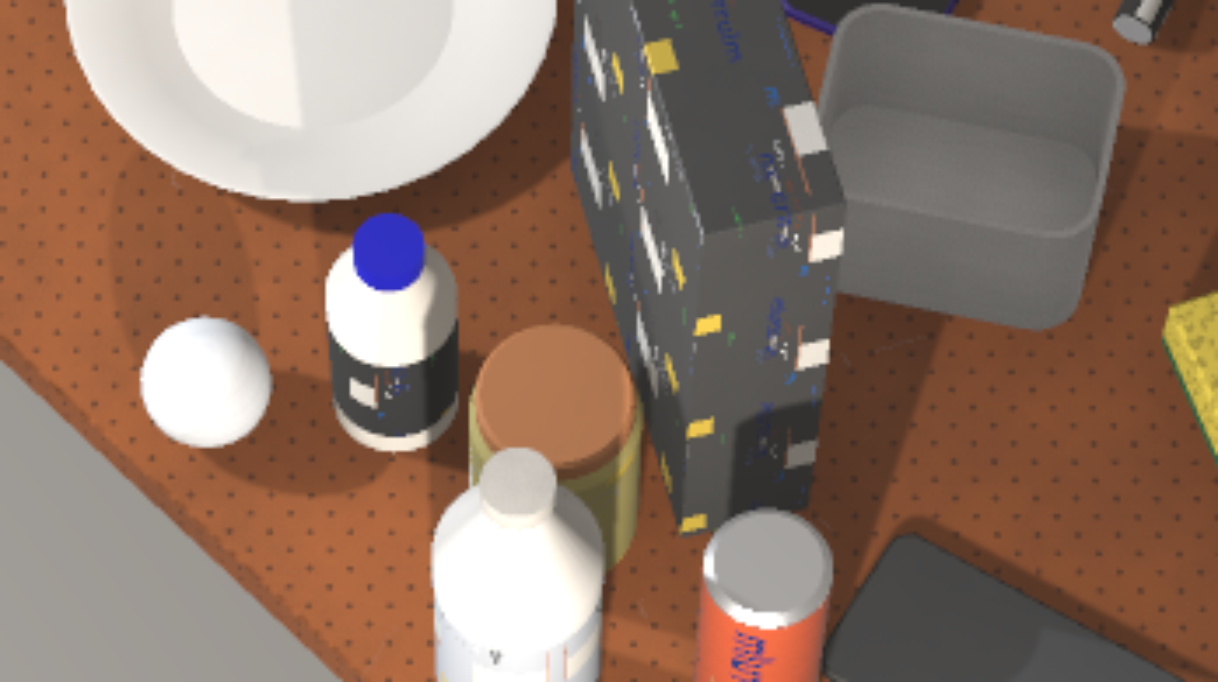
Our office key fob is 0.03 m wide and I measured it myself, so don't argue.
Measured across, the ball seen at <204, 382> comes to 0.06 m.
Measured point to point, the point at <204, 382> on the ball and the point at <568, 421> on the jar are 0.18 m apart.
